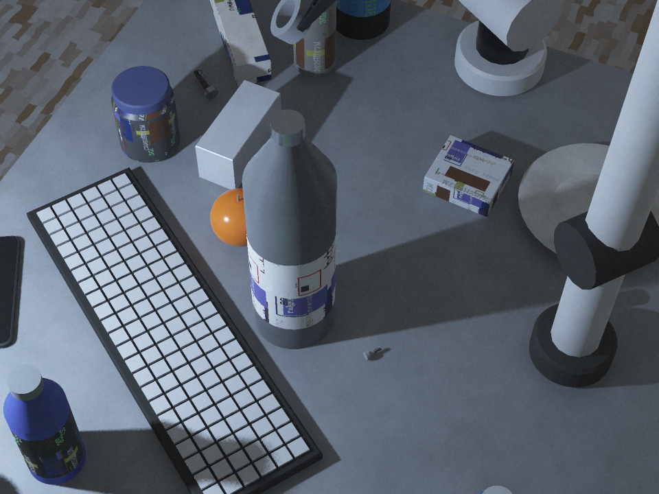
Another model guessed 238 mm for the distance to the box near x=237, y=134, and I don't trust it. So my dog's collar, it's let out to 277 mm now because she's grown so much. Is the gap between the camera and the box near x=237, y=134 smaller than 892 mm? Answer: no
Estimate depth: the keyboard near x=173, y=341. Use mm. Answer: 1227 mm
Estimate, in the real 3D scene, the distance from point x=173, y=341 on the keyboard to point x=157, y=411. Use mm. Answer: 83 mm
